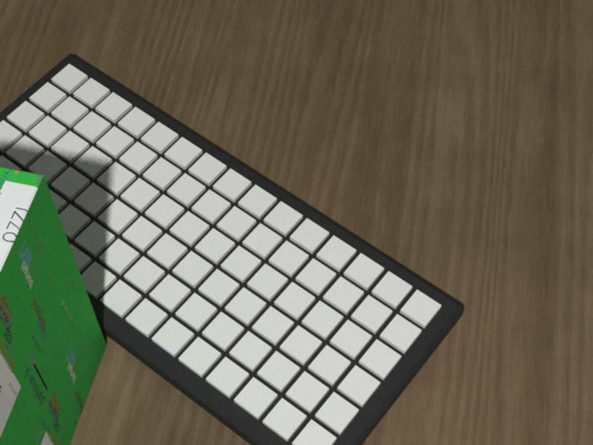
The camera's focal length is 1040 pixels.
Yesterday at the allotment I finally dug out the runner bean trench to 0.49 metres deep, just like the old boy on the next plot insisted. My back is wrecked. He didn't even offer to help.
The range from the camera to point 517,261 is 0.595 metres.
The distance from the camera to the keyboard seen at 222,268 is 0.578 metres.
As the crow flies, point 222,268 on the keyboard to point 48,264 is 0.139 metres.
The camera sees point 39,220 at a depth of 0.436 metres.
